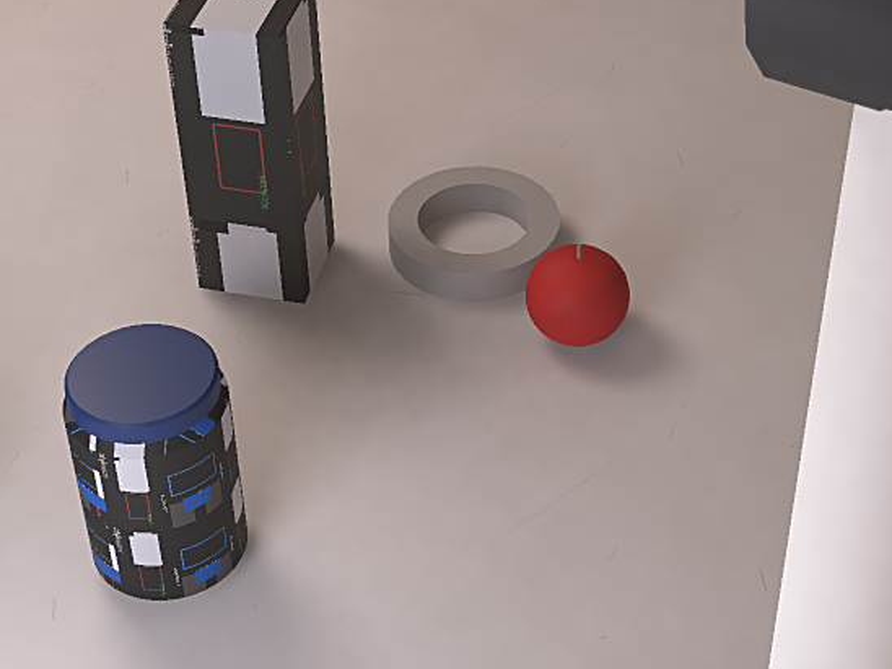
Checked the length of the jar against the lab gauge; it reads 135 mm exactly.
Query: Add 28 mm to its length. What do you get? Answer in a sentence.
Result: That comes to 163 mm.
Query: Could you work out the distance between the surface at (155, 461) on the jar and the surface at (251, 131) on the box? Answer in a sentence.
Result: I get 229 mm.
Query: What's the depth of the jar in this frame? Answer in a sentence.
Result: That's 865 mm.
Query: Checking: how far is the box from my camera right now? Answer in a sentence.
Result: The camera is 1026 mm from the box.
